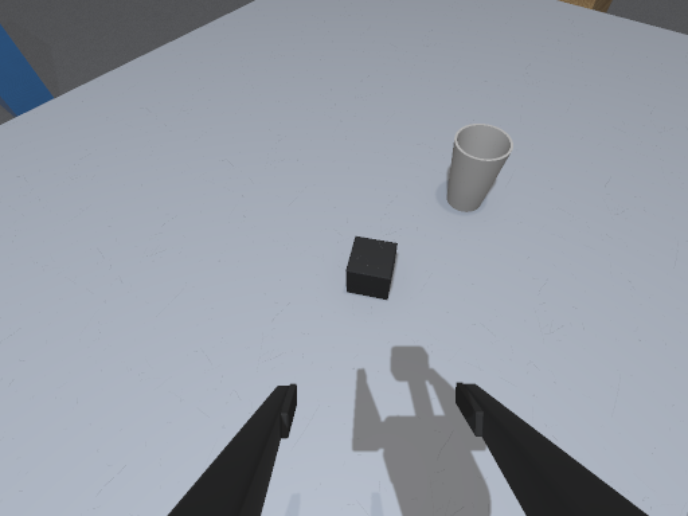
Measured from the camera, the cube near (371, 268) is 39.5 centimeters away.
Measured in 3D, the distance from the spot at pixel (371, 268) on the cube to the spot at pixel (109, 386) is 29 centimeters.
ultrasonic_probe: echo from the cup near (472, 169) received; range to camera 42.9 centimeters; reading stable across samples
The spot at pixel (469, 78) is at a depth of 66.9 centimeters.
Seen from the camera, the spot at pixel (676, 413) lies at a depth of 35.2 centimeters.
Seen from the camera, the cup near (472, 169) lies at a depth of 42.9 centimeters.
